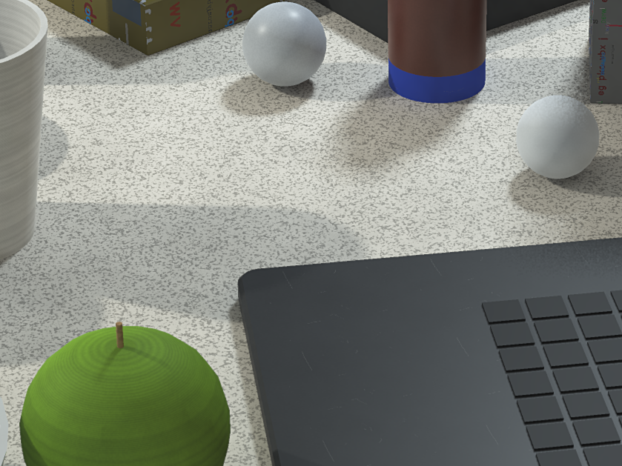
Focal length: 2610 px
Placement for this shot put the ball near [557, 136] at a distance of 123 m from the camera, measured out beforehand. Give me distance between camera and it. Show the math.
123 m can't be right, so I'll go by the picture.
Physical size ≈ 3.9 cm
Opposite edges: (516, 136), (598, 136)
Size in pixels = 598 − 516 = 82 px
Distance = focal length × physical size ÷ size in pixels = 2610 × 3.9 ÷ 82 = 124.1 cm
